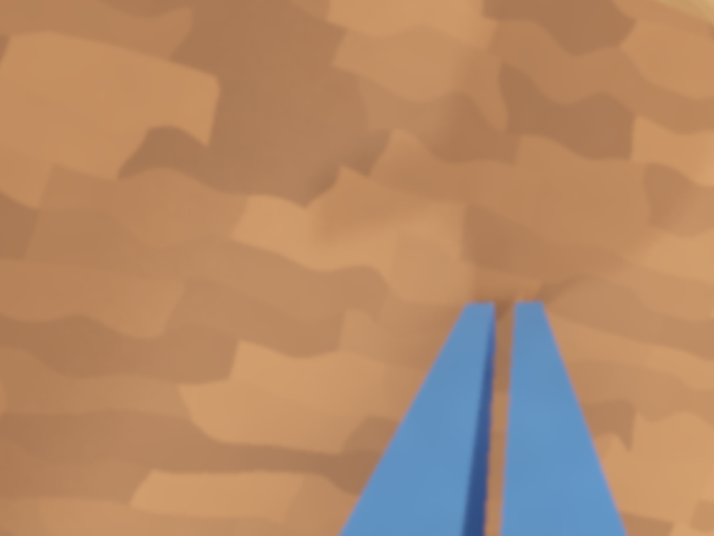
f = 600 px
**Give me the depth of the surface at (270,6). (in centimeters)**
13

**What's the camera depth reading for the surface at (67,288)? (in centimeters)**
14.5

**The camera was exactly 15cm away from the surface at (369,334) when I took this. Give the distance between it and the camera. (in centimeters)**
15

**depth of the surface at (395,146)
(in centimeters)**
13.9

